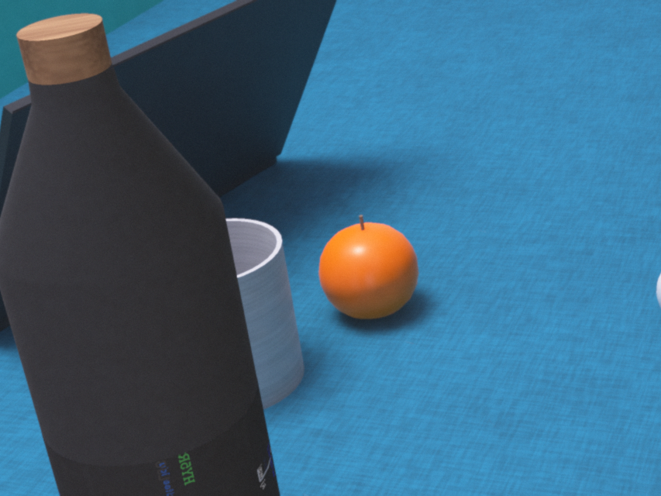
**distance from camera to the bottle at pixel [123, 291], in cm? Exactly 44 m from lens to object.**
It looks closer to 44.2 centimetres, so I'd double-check that 44 m.

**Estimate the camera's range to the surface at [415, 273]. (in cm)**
84.5 centimetres.

